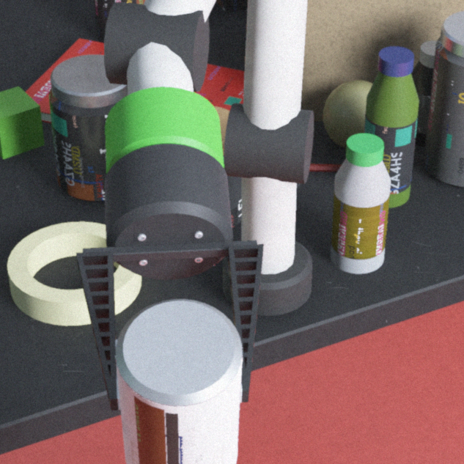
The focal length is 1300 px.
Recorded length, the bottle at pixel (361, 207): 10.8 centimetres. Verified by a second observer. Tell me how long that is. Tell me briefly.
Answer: 10.8 centimetres.
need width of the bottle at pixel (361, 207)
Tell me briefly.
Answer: 3.9 centimetres wide.
